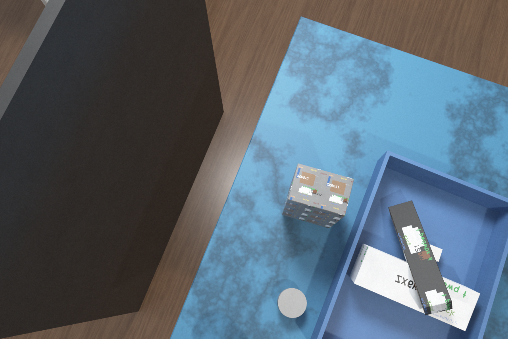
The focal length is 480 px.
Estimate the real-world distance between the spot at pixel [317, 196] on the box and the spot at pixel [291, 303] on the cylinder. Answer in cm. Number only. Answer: 22.3
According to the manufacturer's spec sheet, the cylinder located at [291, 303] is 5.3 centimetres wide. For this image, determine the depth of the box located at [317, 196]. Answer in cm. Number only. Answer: 78.5
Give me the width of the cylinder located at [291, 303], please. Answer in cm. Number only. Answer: 5.3
